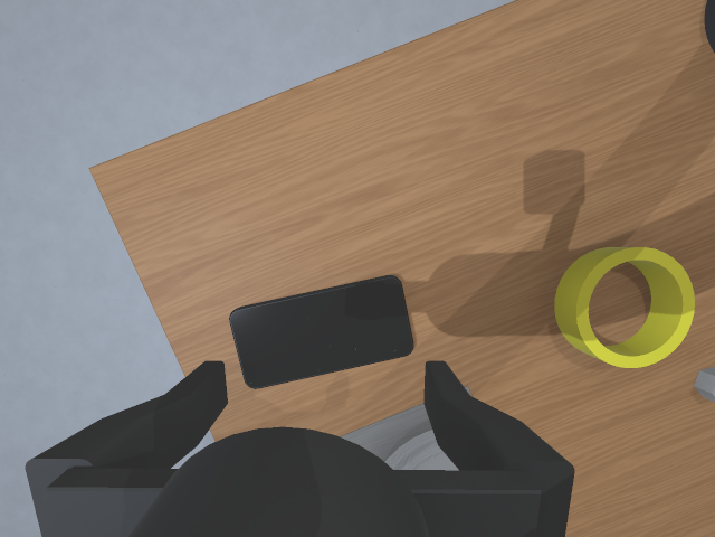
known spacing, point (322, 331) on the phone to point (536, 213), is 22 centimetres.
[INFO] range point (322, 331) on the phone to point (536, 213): 22 centimetres
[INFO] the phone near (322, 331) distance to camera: 25.8 centimetres
